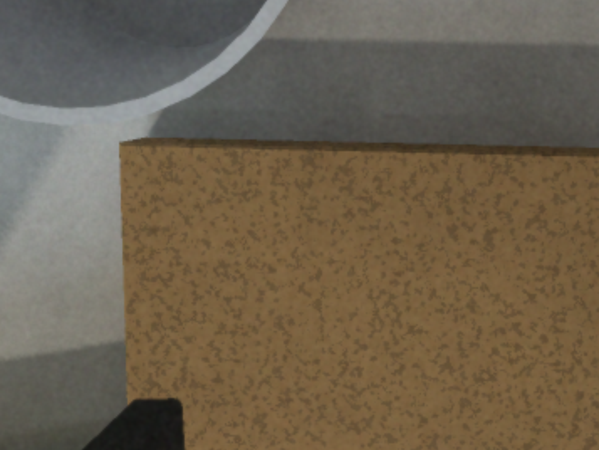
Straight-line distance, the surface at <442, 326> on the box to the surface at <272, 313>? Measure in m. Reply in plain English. I get 0.043 m.
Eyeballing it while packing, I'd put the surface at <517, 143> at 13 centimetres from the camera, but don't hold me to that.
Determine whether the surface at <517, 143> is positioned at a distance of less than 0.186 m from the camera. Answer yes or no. no
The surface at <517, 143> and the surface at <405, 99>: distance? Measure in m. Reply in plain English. ~0.032 m
